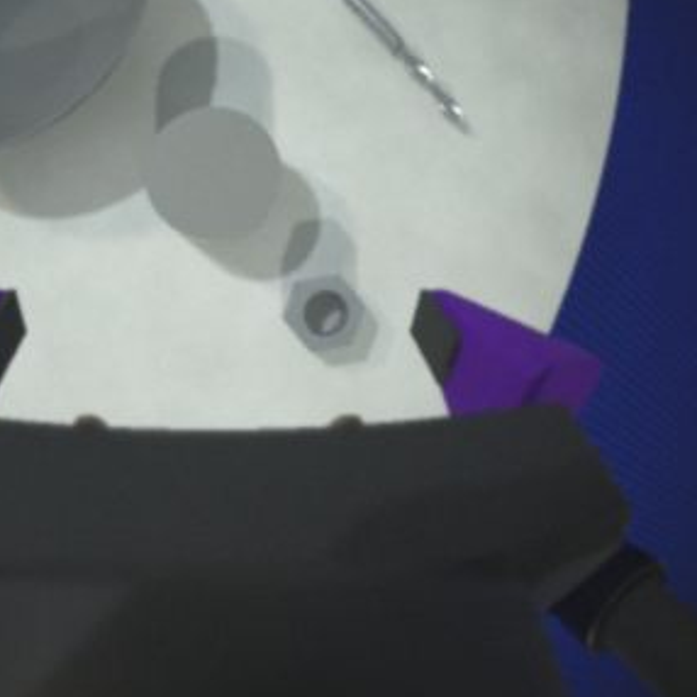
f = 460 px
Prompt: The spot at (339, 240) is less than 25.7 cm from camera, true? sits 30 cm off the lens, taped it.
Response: no

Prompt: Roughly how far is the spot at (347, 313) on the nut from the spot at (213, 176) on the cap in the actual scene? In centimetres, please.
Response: ~11.6 cm

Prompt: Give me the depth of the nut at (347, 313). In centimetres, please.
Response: ~28.7 cm

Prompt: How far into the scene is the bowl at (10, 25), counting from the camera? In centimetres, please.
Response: ~21.2 cm

